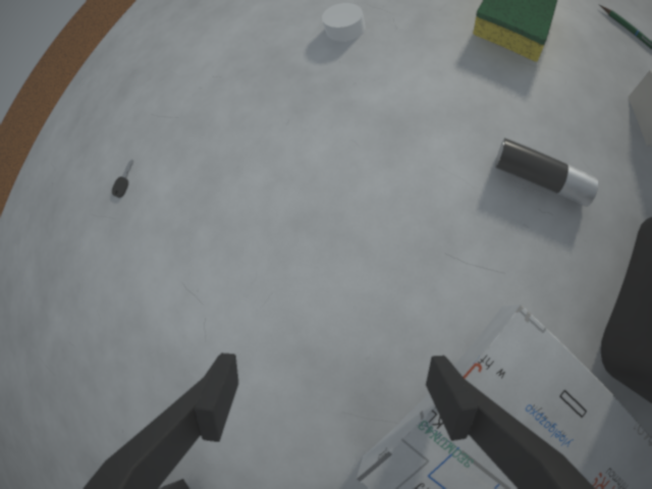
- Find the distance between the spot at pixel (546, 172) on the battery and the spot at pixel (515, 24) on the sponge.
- approx. 12.5 centimetres
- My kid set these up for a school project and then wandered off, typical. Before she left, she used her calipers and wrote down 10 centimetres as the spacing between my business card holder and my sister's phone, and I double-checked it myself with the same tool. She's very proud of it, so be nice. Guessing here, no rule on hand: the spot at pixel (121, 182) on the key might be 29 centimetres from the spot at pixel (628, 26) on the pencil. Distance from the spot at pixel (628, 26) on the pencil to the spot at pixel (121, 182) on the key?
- approx. 52.8 centimetres
